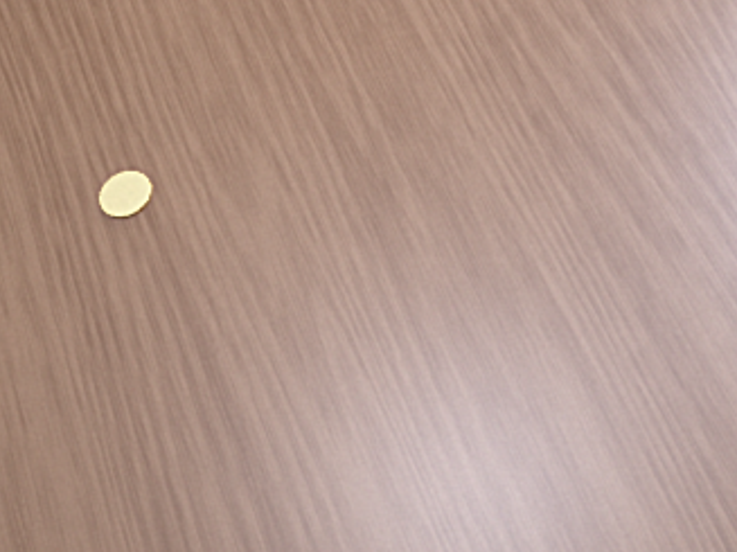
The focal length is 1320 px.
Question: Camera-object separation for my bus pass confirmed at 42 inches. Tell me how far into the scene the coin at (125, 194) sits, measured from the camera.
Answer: ~20.1 inches

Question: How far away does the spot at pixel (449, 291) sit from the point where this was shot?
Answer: ~18 inches

